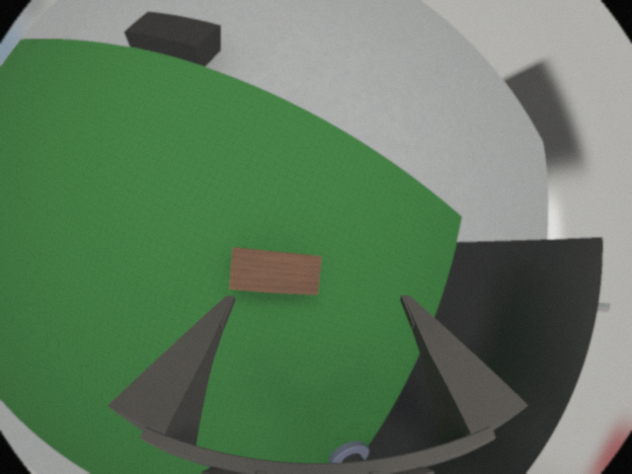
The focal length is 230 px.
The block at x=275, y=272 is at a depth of 26.8 cm.
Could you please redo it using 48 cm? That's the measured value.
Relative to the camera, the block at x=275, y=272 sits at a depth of 48 cm.
